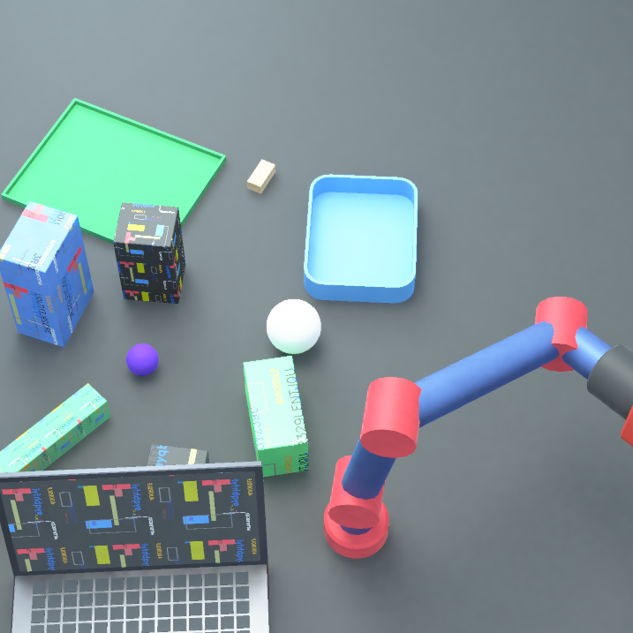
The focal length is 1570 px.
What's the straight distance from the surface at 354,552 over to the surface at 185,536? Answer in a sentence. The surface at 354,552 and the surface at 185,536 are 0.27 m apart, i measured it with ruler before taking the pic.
I get 0.27 m.
